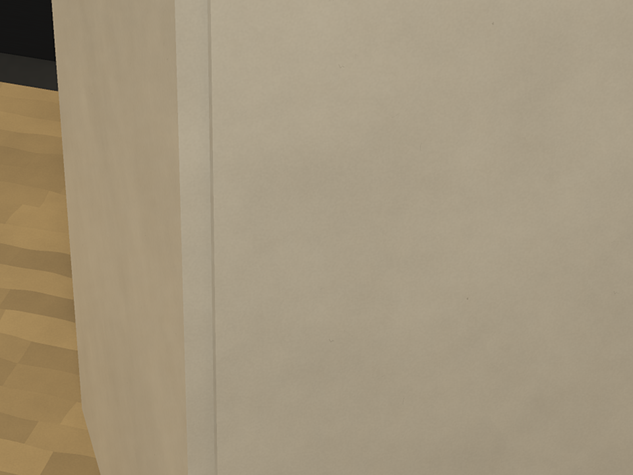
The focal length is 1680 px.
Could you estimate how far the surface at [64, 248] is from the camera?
~86.6 centimetres
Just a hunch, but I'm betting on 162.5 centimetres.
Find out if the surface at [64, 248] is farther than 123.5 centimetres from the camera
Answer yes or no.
No
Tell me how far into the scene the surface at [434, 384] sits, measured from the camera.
~49.7 centimetres
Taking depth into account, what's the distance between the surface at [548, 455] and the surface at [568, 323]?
~5.2 centimetres
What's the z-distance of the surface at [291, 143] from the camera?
~43.4 centimetres
